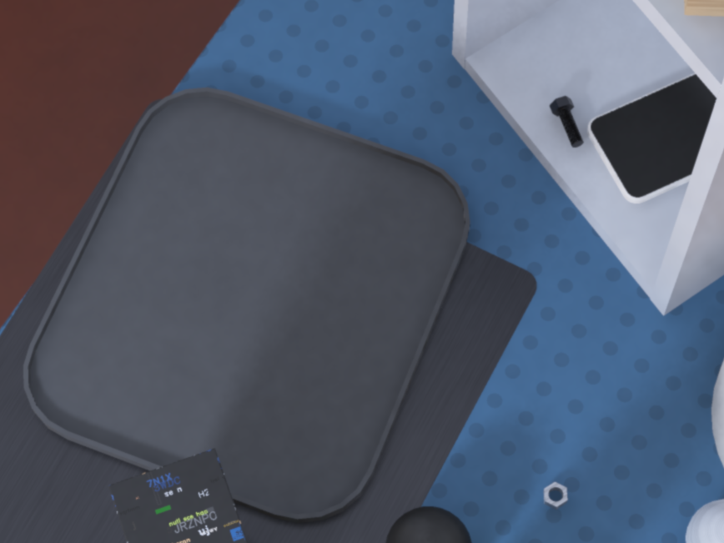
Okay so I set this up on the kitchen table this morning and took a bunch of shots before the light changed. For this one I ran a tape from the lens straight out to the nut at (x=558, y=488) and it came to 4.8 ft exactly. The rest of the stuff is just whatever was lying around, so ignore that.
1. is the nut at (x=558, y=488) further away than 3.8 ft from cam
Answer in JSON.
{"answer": true}
